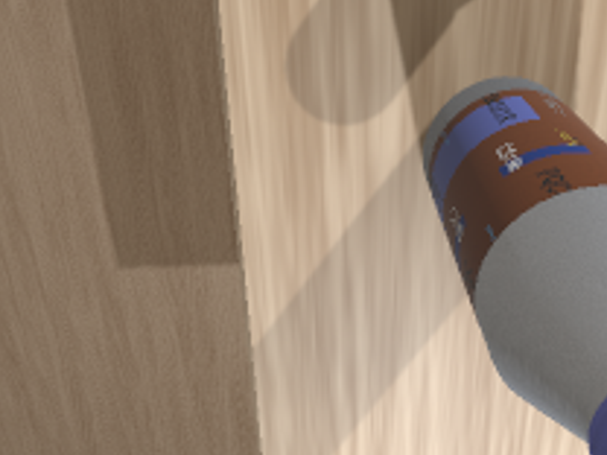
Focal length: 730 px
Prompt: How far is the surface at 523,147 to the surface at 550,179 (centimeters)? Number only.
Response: 2.1

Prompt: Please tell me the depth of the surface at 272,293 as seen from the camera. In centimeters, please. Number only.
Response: 27.2

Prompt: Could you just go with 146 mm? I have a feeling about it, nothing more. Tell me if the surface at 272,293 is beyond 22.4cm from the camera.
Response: yes

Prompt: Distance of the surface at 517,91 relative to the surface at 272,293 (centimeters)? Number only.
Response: 11.2

